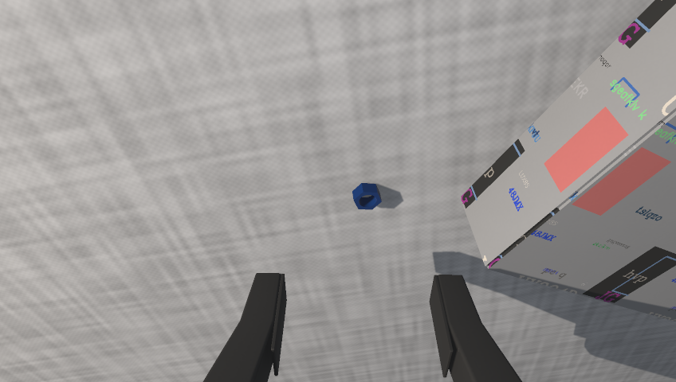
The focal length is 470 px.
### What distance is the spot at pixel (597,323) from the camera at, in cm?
28.4 cm from the camera.

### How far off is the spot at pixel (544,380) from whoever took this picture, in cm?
The depth is 34.1 cm.

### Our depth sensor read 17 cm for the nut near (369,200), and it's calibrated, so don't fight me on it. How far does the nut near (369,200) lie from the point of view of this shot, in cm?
It's 17 cm, as stated.

